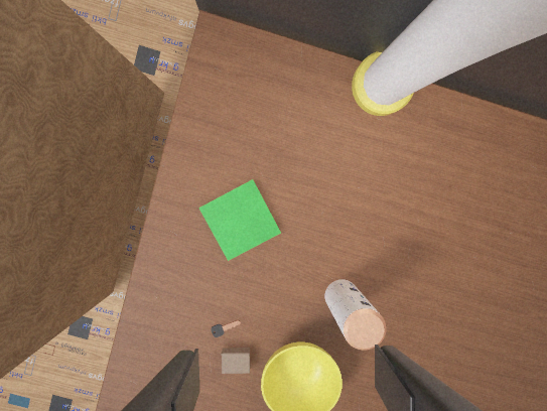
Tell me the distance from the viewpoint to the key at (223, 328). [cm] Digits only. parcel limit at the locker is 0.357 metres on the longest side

55.1

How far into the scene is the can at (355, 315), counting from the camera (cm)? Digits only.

42.3

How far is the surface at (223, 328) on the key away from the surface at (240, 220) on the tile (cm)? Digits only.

17.8

